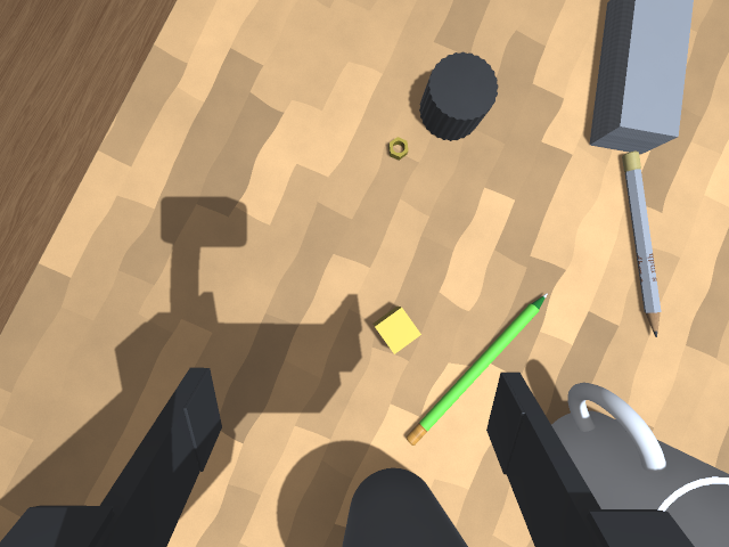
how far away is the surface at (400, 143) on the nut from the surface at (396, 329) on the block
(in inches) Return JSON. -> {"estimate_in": 5.2}
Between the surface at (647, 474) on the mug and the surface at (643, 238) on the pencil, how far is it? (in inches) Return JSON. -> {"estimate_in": 6.2}
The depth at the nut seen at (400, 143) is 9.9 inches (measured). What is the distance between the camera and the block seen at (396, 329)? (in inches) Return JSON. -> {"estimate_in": 8.9}
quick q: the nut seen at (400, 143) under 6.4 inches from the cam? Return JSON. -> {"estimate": false}
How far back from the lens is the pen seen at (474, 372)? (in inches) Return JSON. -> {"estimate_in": 9.5}
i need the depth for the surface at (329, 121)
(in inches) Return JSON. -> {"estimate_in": 10}
